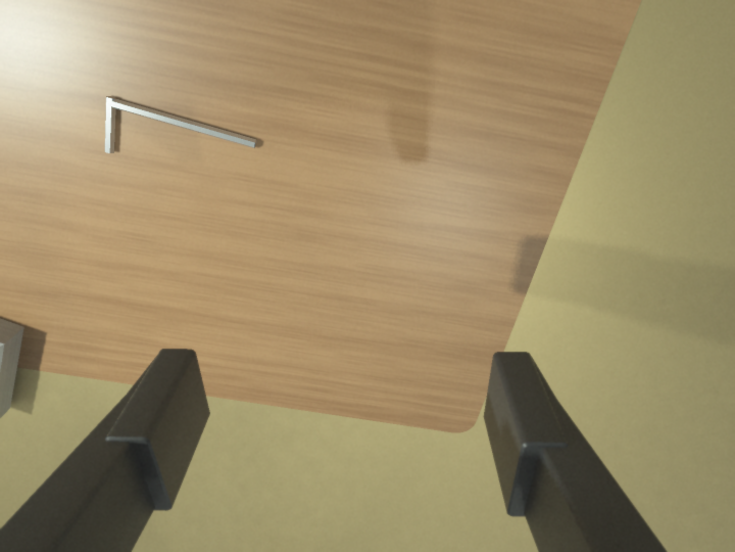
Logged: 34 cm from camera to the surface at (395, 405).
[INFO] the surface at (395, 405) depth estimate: 34 cm
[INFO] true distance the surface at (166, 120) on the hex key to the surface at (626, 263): 27 cm
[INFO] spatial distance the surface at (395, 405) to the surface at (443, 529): 14 cm
